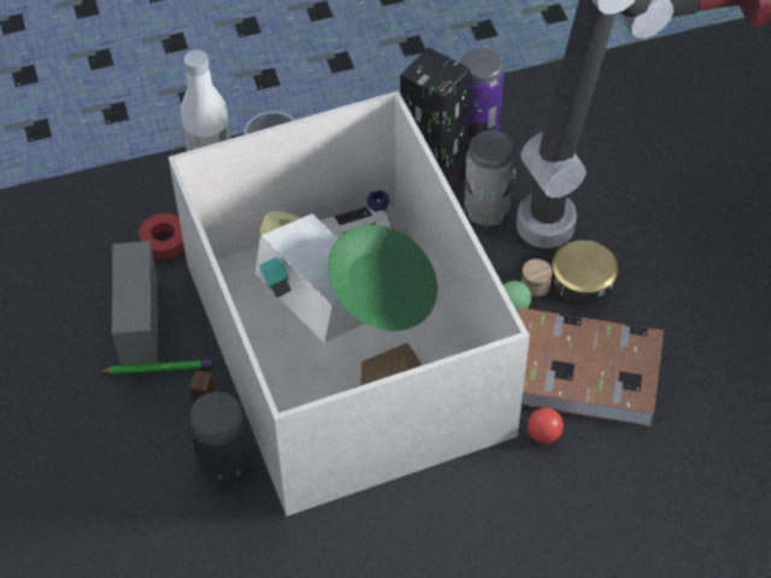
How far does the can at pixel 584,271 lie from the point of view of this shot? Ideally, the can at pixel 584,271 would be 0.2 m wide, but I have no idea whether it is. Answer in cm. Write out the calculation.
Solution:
True size: about 8.4 cm
Opposite edges: (552, 265), (615, 278)
Size in pixels = sqrt((615 - 552)^2 + (278 - 265)^2) = 64 px
Focal length: about 1570 px
Depth = focal length * true size / size in pixels = 1570 * 8.4 / 64 = 206.1 cm
